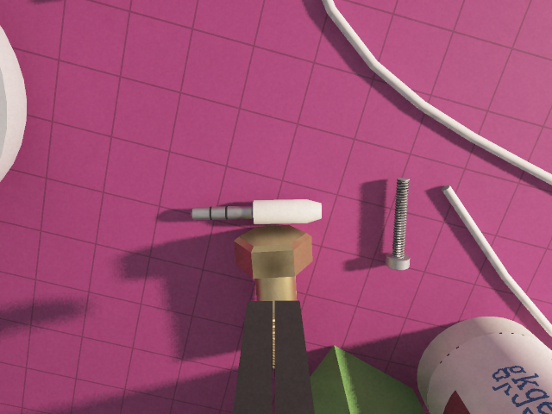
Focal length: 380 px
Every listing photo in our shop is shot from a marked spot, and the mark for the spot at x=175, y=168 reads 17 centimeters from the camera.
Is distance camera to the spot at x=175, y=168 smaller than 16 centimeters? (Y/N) N
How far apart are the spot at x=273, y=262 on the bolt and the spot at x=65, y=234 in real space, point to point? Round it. 10 centimeters
